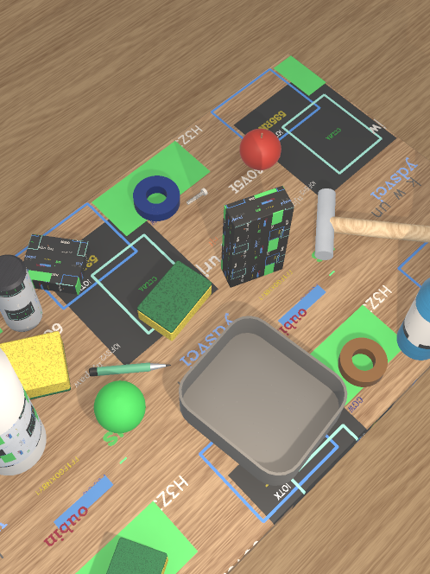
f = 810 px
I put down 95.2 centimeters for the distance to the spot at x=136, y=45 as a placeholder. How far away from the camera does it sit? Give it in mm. 2449 mm.
